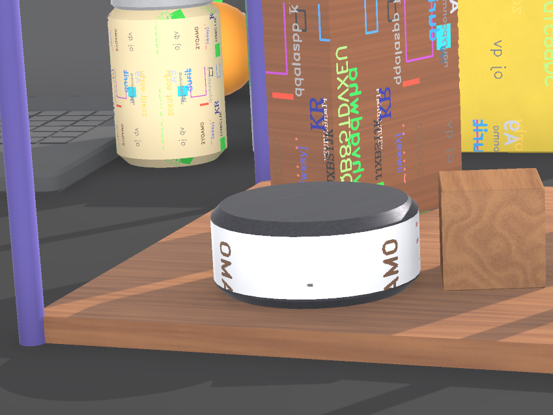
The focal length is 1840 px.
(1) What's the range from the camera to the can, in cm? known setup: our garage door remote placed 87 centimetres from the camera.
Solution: Close to 71.1 cm.
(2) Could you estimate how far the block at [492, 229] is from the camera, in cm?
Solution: 73.2 cm or so.
